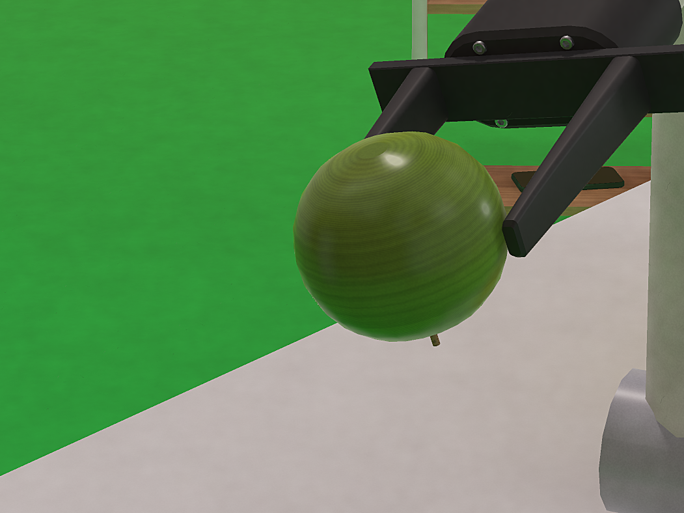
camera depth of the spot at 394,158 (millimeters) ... 744
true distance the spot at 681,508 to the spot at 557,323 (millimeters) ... 439
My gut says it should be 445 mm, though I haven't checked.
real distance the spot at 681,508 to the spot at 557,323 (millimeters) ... 439
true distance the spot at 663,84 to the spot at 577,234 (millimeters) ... 870
